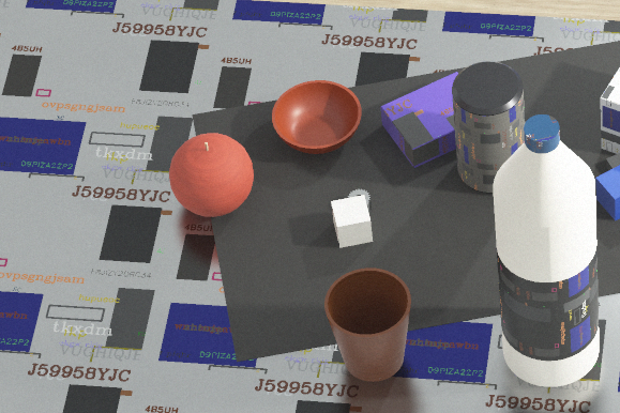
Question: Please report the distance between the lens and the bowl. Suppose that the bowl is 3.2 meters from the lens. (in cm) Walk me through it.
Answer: Distance = 320.0 cm (your figure)
So the depth is 320.0 cm.
